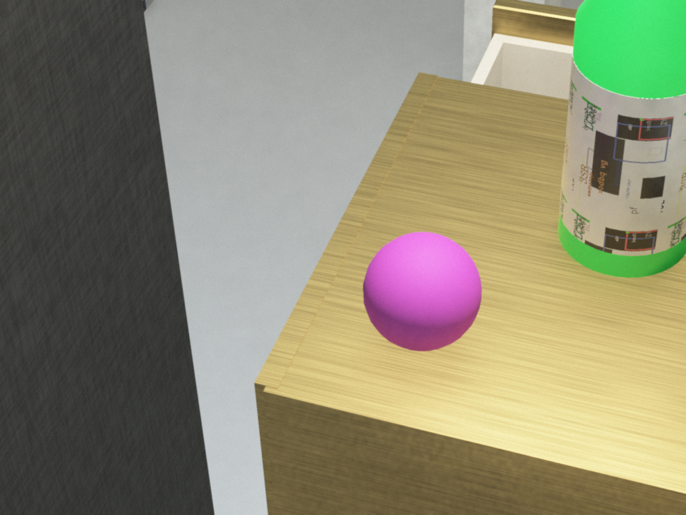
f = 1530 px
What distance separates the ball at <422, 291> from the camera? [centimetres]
70 centimetres.
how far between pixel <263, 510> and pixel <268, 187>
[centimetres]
74 centimetres.
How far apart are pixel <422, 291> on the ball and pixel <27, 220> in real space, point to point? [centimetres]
70 centimetres.
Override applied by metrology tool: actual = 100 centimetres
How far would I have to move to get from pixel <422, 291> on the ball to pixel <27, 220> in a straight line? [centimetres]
100 centimetres.
